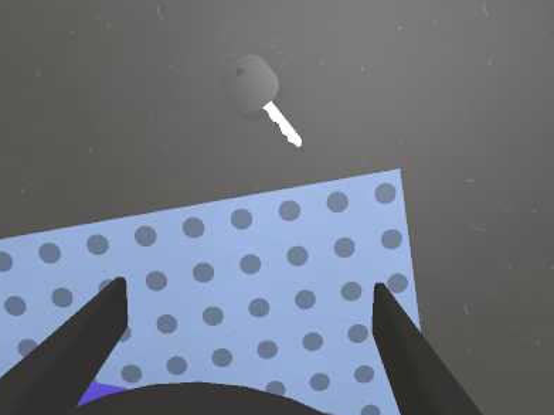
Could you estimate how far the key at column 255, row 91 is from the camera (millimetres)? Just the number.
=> 252
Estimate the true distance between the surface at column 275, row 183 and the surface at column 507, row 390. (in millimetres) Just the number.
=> 184
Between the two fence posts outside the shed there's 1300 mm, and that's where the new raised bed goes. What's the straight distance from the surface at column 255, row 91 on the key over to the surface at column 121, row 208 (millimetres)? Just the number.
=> 94
